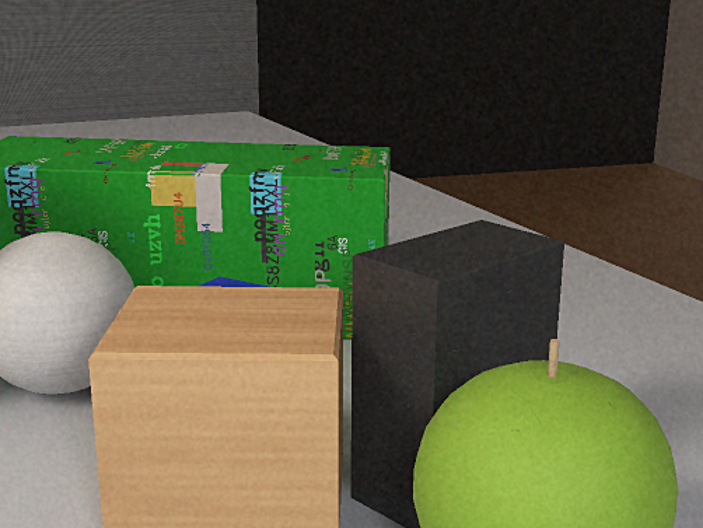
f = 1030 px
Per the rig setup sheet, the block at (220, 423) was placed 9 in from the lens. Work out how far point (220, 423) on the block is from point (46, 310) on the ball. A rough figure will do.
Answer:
~4 in
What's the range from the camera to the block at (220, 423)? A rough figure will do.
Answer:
9 in
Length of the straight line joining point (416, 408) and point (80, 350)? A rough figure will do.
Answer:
~5 in
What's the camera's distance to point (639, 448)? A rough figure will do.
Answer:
~8 in
